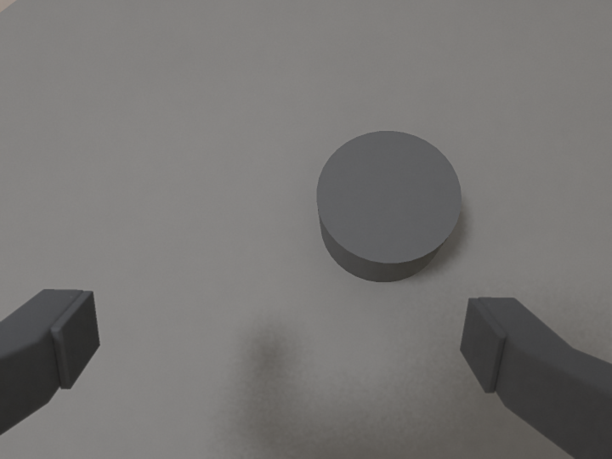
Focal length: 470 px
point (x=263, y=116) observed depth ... 220 millimetres
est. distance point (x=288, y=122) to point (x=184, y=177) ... 54 millimetres
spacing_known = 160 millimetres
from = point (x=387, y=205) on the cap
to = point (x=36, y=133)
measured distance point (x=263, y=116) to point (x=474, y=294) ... 112 millimetres
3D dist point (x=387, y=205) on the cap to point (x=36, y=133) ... 160 millimetres
